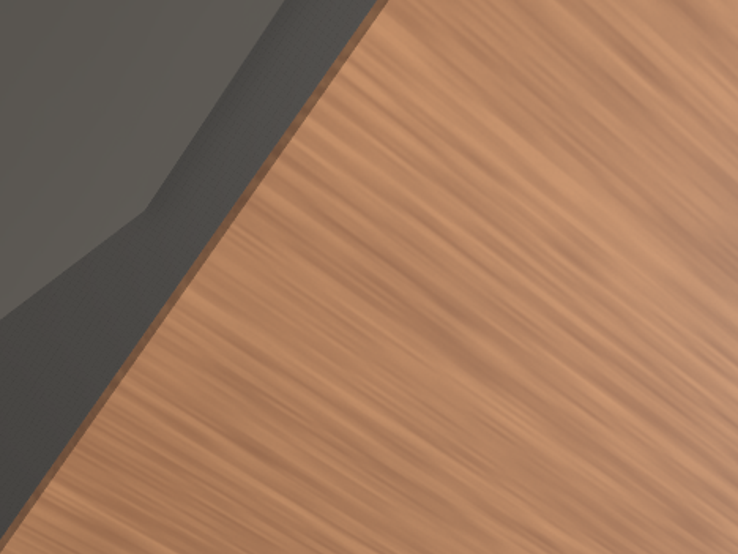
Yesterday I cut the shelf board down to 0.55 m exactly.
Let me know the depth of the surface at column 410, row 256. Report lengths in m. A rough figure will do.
About 0.17 m.

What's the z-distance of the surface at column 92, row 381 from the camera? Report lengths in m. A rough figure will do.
About 1.11 m.

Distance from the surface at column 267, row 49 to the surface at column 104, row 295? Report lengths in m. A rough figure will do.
About 0.43 m.

